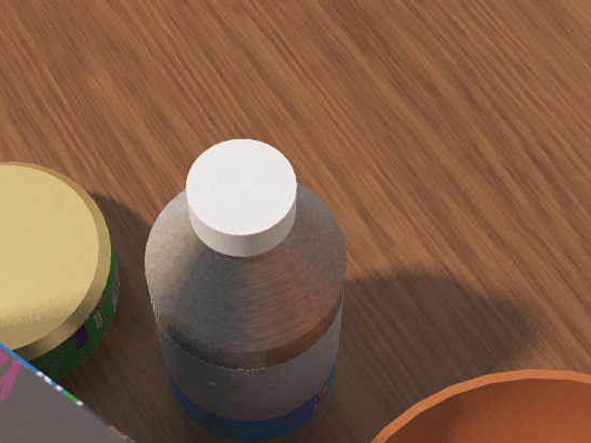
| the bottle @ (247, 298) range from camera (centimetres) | 33.4 |
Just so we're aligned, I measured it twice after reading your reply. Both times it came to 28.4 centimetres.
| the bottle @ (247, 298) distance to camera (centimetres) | 28.4 |
